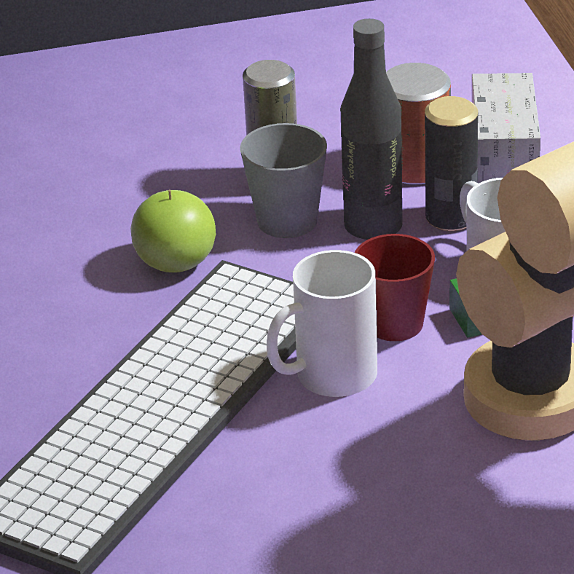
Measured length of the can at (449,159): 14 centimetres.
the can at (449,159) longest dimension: 14 centimetres
